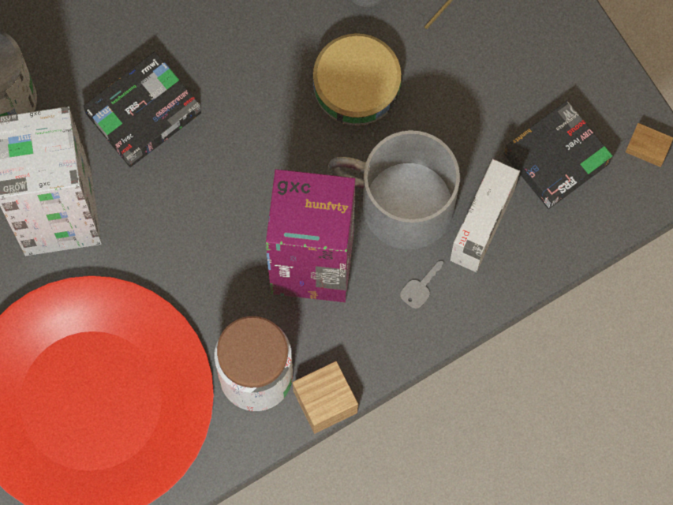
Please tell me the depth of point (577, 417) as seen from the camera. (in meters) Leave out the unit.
3.1
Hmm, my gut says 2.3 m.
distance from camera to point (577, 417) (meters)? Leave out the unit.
3.1
